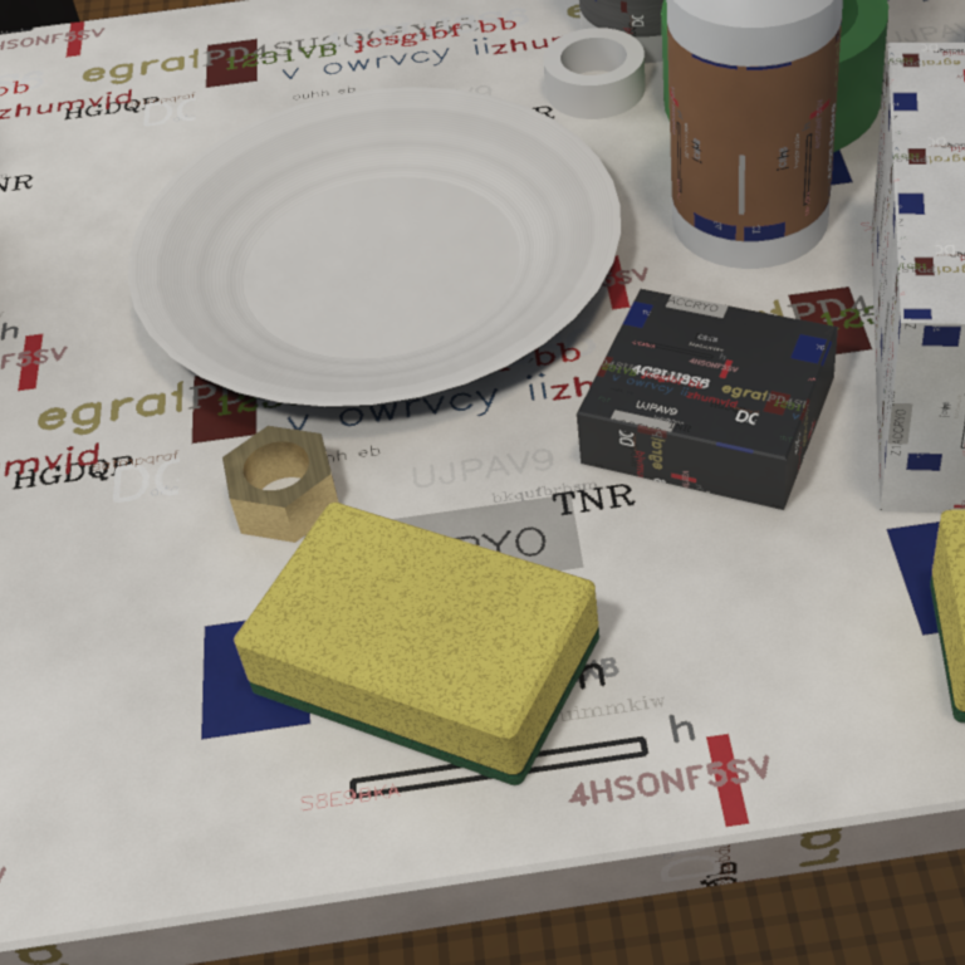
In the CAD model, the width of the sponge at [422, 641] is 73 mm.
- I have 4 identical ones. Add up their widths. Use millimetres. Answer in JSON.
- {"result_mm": 292}
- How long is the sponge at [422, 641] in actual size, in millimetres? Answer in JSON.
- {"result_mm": 109}
